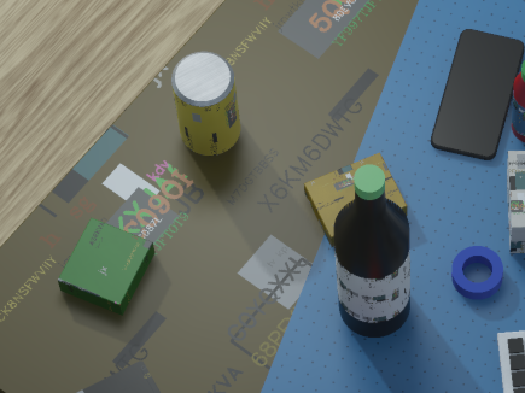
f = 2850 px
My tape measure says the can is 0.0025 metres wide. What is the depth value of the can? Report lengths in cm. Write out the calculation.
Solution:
0.0025 metres can't be right, so I'll go by the picture.
Physical span ≈ 6.4 cm
Edges: (177, 108), (236, 98)
Span in the image = √((236 - 177)² + (108 - 98)²) = 60 px
Distance = focal length · physical span / span in the image = 2850 · 6.4 / 60 = 304.0 cm
